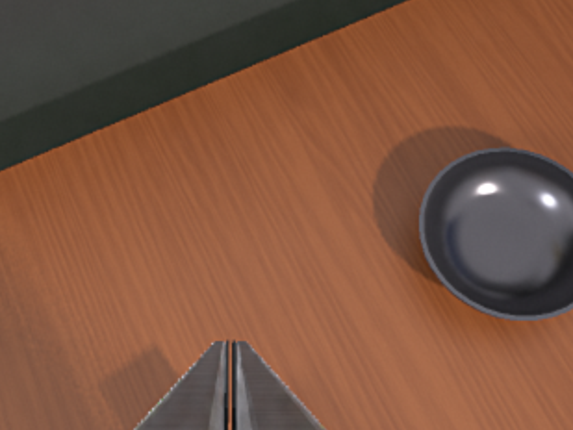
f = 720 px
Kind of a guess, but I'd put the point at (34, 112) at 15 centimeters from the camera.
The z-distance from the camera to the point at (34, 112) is 67 centimeters.
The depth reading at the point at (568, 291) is 51 centimeters.
